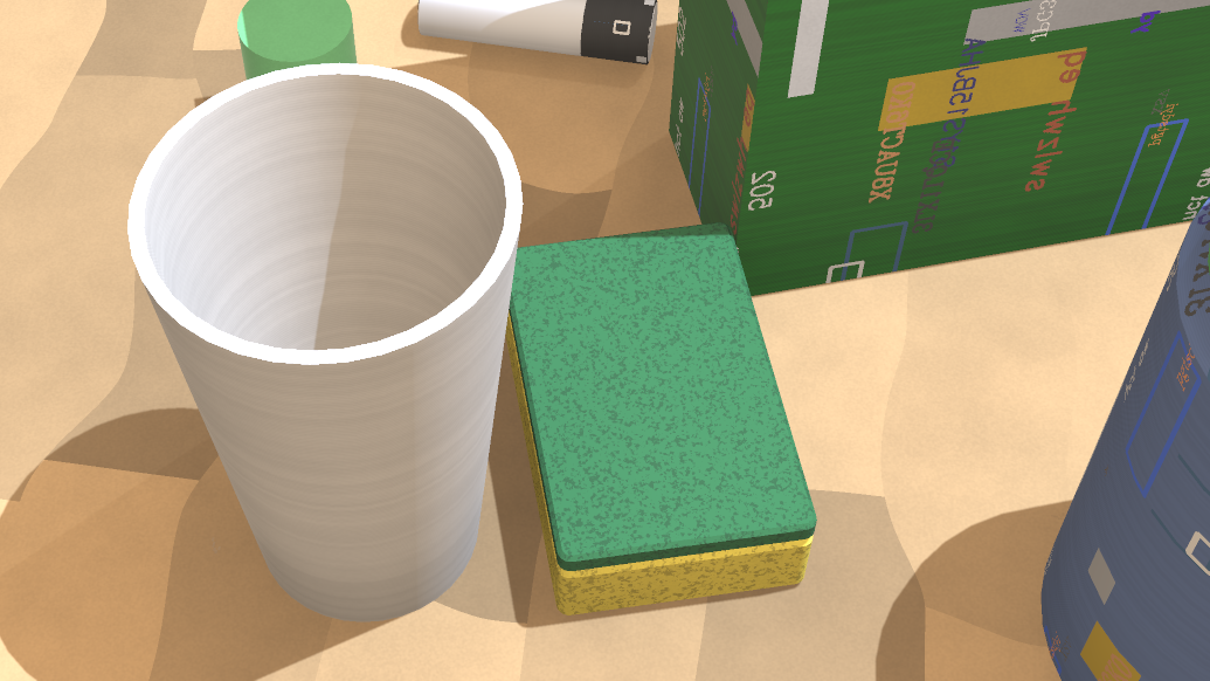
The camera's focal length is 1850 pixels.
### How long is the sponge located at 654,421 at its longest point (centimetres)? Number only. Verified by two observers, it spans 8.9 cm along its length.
8.9

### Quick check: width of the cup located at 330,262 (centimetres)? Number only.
6.8

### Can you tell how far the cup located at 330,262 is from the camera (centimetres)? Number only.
39.8

